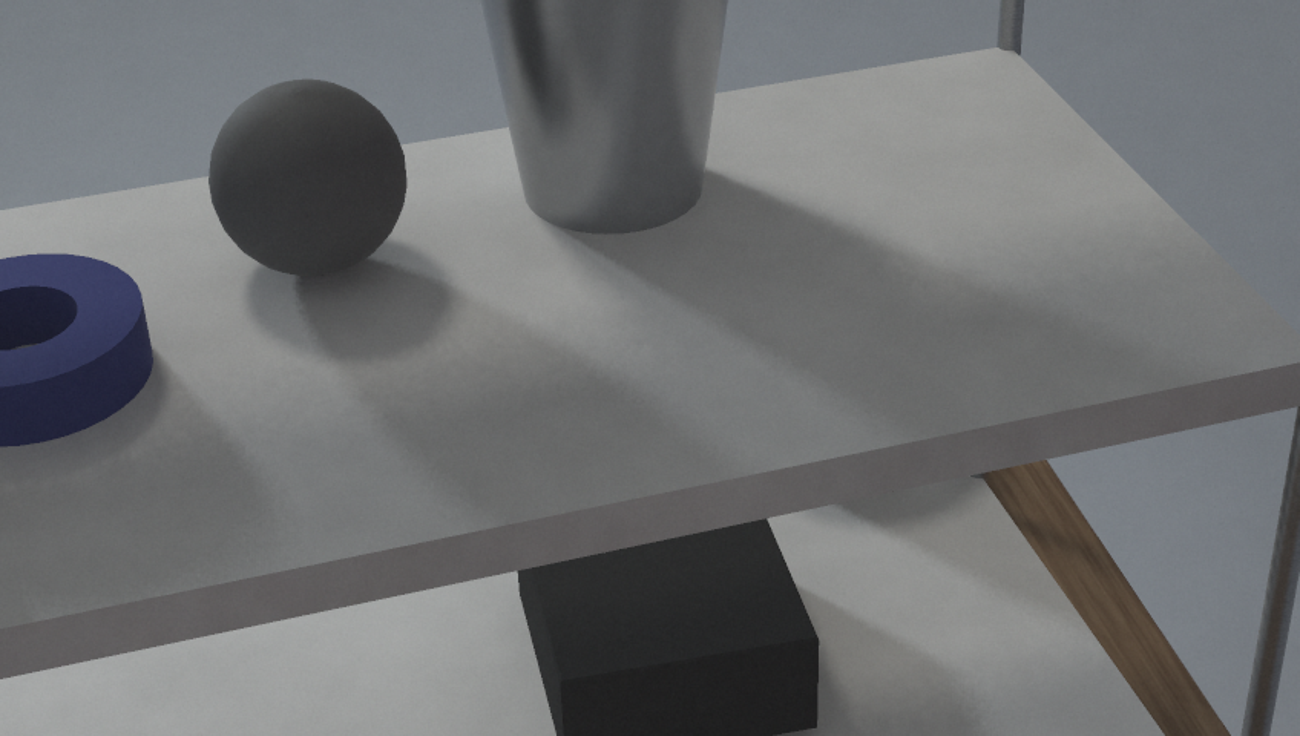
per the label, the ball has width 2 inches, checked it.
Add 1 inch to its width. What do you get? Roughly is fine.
3 inches
